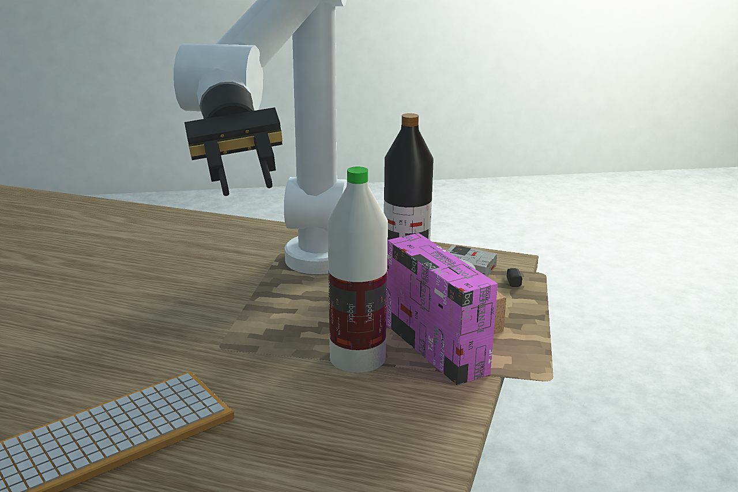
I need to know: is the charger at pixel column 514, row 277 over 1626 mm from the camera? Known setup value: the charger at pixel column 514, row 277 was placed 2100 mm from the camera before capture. yep
